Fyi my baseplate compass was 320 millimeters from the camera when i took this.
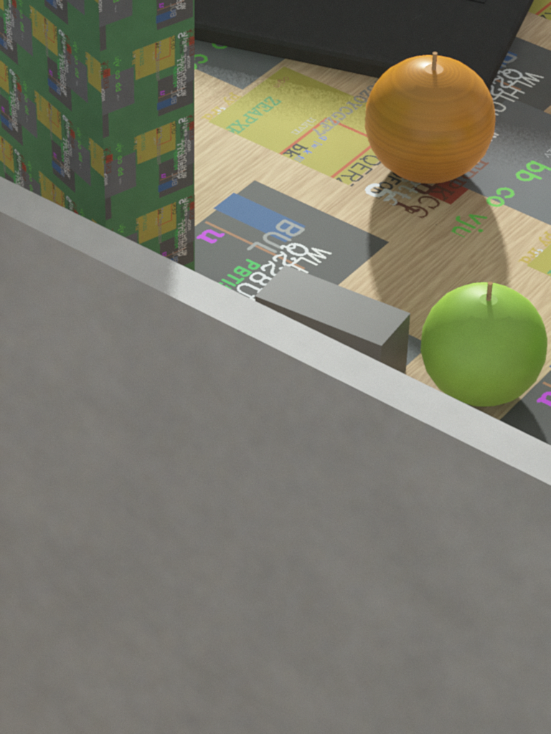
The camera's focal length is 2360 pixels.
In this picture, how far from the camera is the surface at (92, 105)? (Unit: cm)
It's roughly 114.5 cm from the lens.
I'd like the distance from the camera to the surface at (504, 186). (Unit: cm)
Around 131.2 cm.
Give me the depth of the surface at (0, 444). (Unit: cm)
I'd estimate 116.8 cm.
